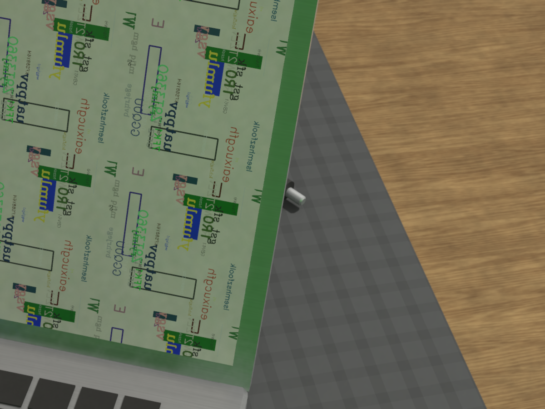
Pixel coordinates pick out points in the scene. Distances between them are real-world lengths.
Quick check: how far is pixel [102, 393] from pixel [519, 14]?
199 centimetres
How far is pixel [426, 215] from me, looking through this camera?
192.3 centimetres
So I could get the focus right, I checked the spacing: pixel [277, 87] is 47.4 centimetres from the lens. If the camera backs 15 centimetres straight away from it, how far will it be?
62.4 centimetres
